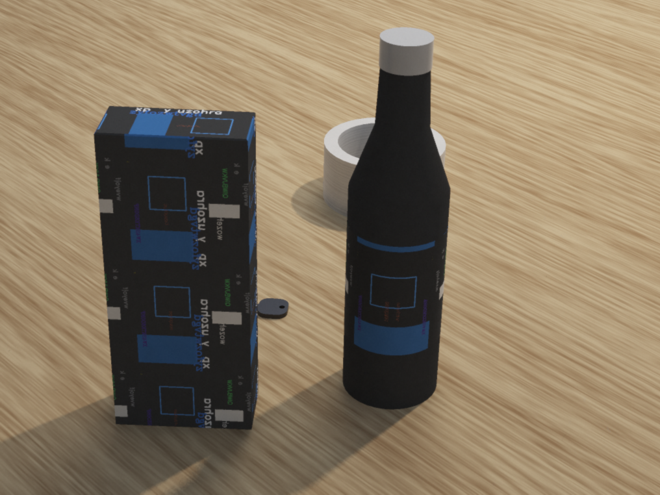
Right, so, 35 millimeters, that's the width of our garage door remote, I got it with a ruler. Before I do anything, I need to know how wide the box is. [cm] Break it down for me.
Distance from the camera ≈ 69.1 cm
Edges: (104, 268), (256, 267)
Apparent span = √((256 − 104)² + (268 − 267)²) = 152 px
Focal length ≈ 1240 px
True span = distance from the camera × apparent span ÷ focal length = 69.1 × 152 ÷ 1240 = 8.5 cm
